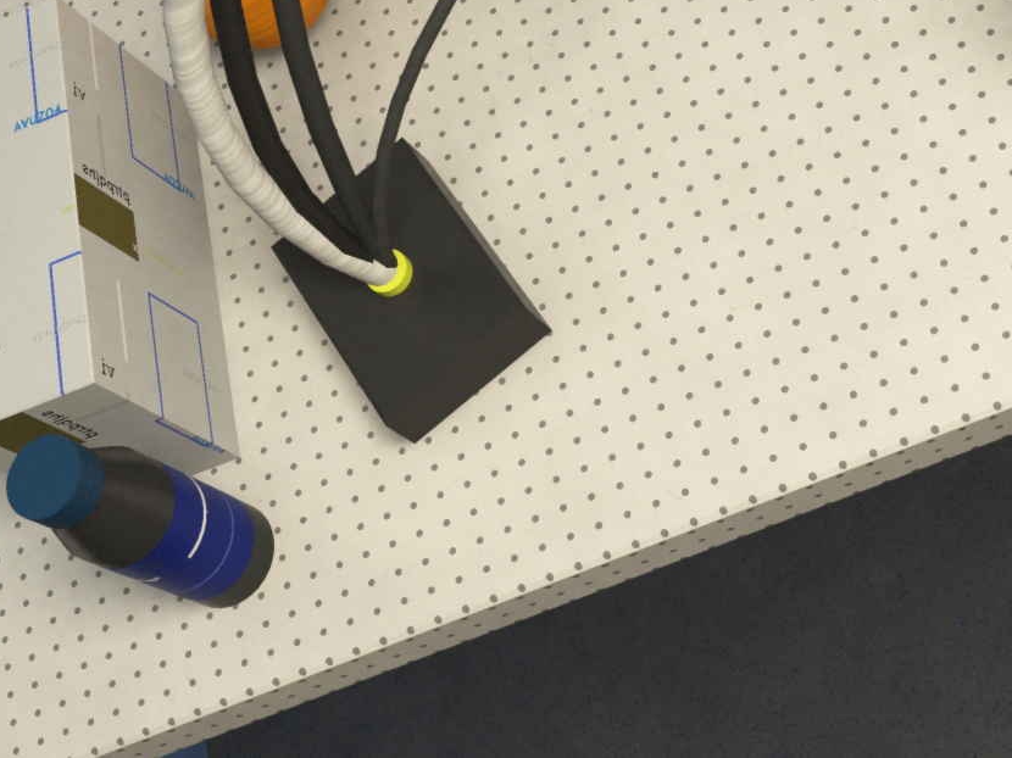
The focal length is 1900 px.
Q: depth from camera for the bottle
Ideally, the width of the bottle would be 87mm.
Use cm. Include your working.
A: Physical span ≈ 4.1 cm
Opposite edges: (115, 572), (164, 464)
Span in the image = √((164 − 115)² + (572 − 464)²) = 119 px
Distance from the camera = focal length × physical span ÷ span in the image = 1900 × 4.1 ÷ 119 = 65.5 cm
